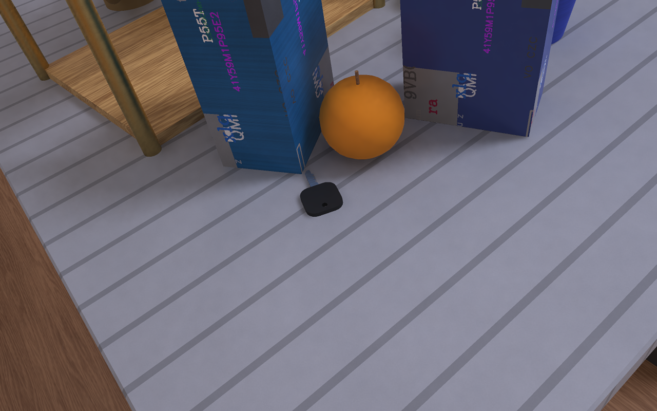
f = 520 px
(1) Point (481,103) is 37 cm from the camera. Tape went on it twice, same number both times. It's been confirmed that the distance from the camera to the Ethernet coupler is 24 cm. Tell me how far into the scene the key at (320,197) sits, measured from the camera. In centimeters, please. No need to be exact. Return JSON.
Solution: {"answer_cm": 36}
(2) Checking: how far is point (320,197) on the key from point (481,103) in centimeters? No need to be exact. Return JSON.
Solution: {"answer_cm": 13}
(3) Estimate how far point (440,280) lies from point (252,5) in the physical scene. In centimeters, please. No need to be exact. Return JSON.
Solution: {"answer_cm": 19}
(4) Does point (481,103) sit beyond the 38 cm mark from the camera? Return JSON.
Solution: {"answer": false}
